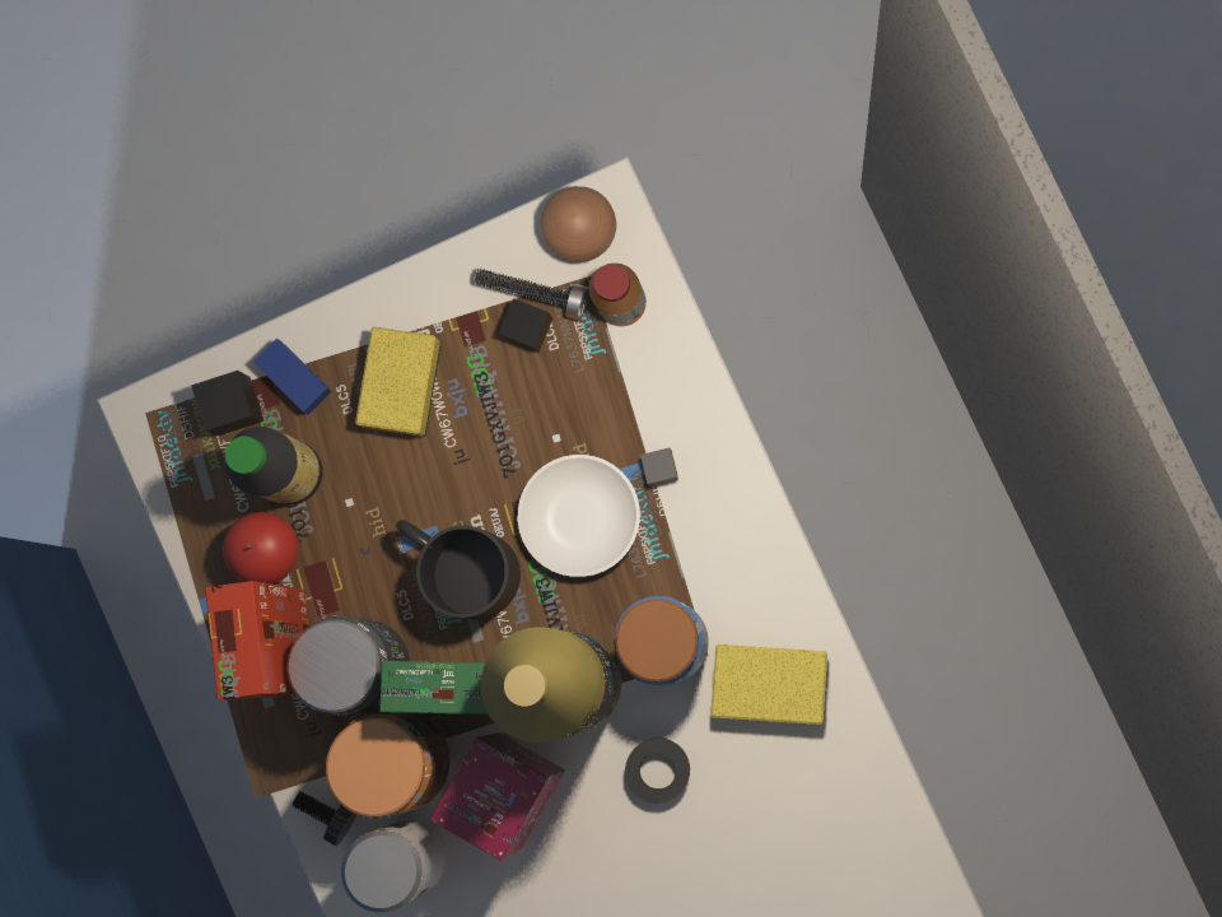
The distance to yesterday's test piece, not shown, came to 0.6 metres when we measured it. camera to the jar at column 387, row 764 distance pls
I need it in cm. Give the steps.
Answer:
Real size ≈ 10.6 cm
Opposite edges: (326, 765), (448, 765)
Size in pixels = 448 - 326 = 122 px
Focal length ≈ 2140 px
Depth = focal length * real size / size in pixels = 2140 * 10.6 / 122 = 185.9 cm
